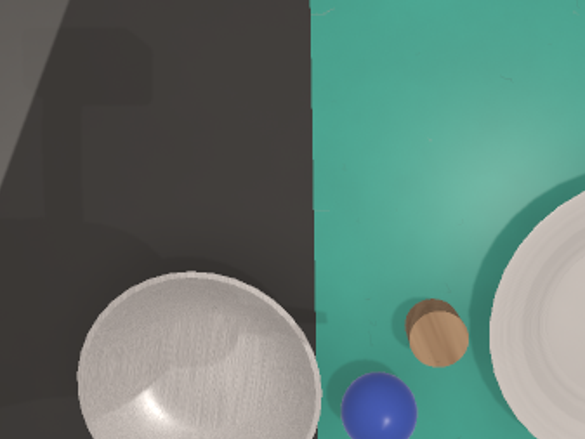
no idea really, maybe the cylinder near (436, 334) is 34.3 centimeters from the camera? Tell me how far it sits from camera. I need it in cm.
The distance between the lens and the cylinder near (436, 334) is 25.4 cm.
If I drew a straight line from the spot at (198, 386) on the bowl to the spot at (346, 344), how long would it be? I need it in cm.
Measured point to point, the spot at (198, 386) on the bowl and the spot at (346, 344) are 8.6 cm apart.
